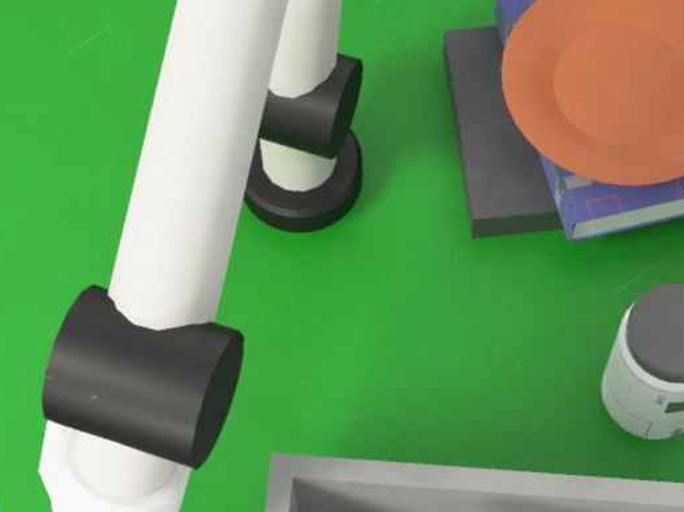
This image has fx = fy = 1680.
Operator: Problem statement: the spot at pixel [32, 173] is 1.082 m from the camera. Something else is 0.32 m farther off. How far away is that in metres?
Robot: 1.402
